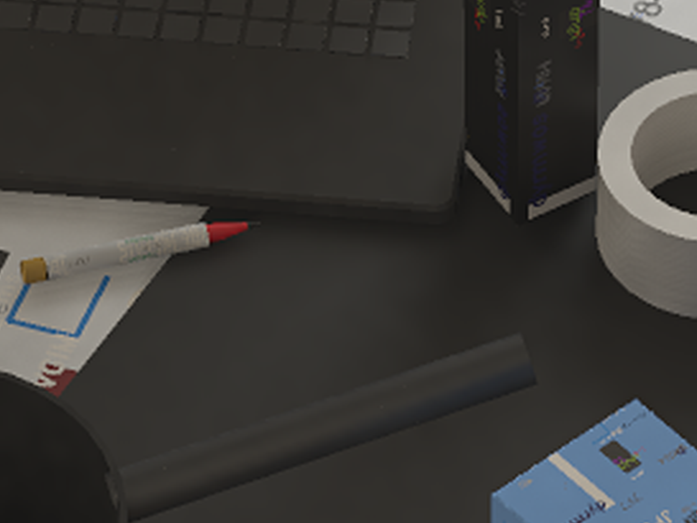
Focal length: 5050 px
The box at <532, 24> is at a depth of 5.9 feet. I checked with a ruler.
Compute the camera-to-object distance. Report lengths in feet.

5.9 feet

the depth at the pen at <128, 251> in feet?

6.1 feet

